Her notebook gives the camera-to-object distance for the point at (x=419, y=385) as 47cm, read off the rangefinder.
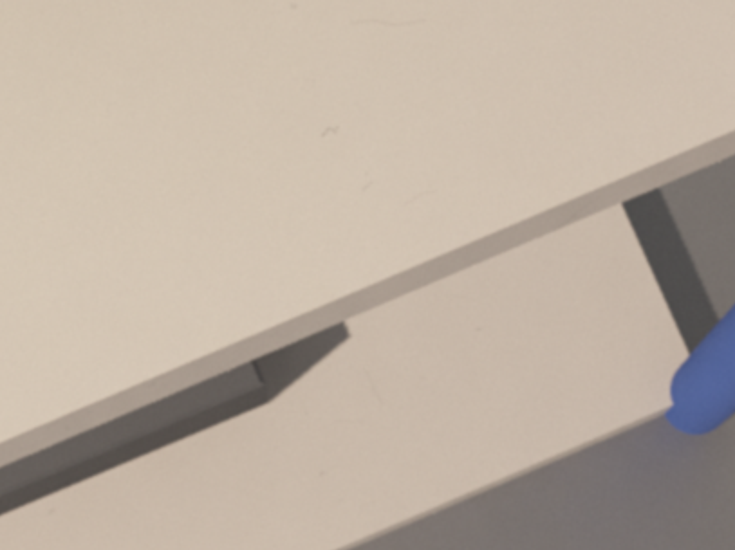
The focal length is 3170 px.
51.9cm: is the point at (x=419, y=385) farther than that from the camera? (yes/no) no
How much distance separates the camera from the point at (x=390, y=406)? That's 46.9cm.
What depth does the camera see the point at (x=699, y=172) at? That's 48.8cm.
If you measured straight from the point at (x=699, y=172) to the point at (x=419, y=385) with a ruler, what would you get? It comes to 5.7cm.
